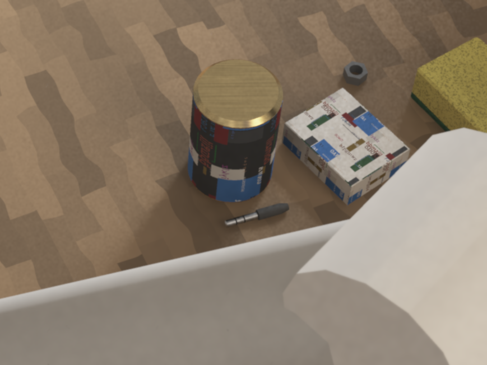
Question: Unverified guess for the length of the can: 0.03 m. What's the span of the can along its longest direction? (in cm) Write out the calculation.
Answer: Depth ≈ 126.5 cm
Endpoints: (230, 202), (240, 59)
Span in pixels = √((240 − 230)² + (202 − 59)²) = 143 px
Focal length ≈ 1500 px
Real span = depth × span in pixels ÷ focal length = 126.5 × 143 ÷ 1500 = 12.1 cm
